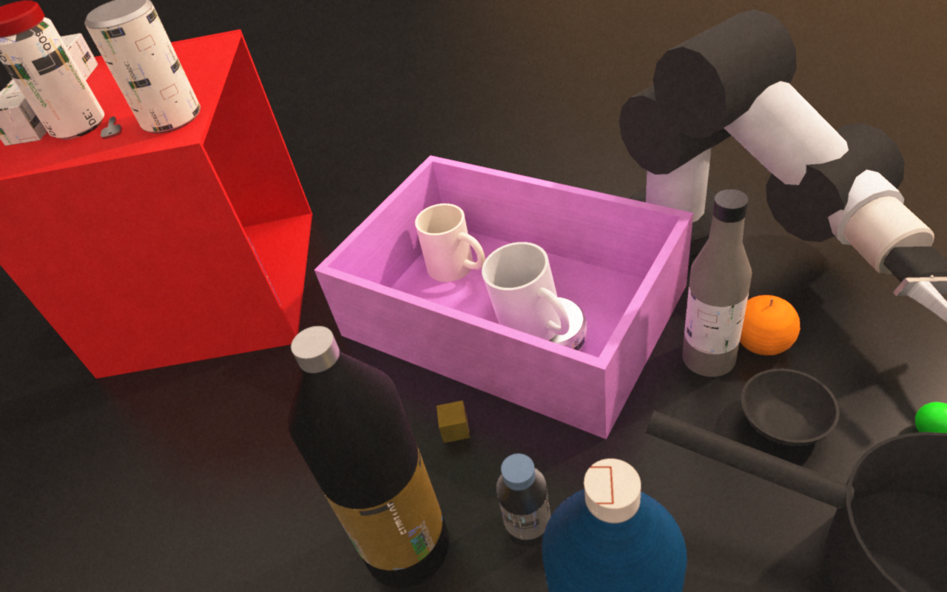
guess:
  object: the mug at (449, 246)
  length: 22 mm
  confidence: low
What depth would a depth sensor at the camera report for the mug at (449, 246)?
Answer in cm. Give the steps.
Actual size ≈ 10.7 cm
Edge pixels: (428, 207), (462, 276)
Size in pixels = √((462 - 428)² + (276 - 207)²) = 77 px
Focal length ≈ 690 px
Depth = focal length · actual size / size in pixels = 690 · 10.7 / 77 = 95.9 cm
